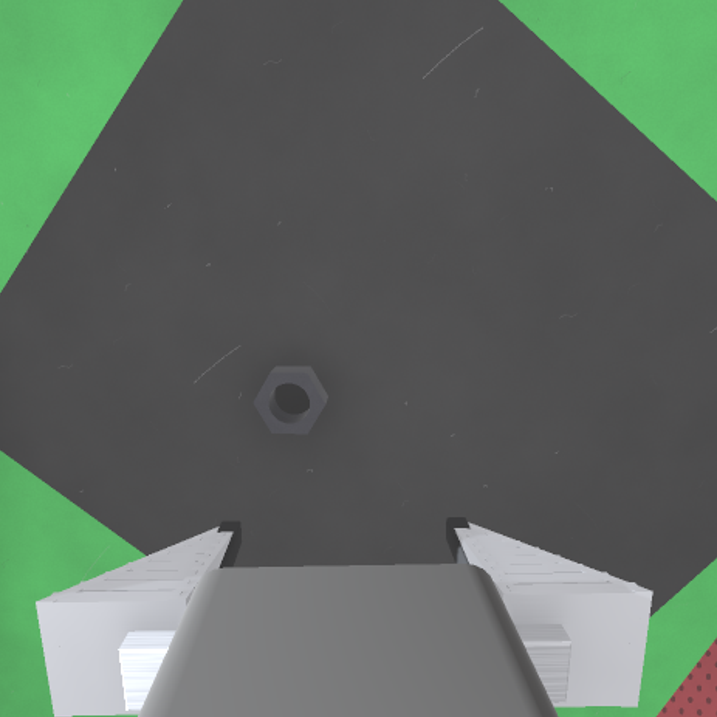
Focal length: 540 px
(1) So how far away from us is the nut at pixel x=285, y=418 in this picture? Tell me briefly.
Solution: 22.2 cm or so.
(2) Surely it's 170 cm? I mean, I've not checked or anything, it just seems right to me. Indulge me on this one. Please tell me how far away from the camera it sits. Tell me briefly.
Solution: About 22.2 cm from the camera.
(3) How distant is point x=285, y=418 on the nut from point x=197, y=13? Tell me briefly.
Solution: That's roughly 15.7 cm.
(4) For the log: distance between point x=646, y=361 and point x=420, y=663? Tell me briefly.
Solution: 19.2 cm
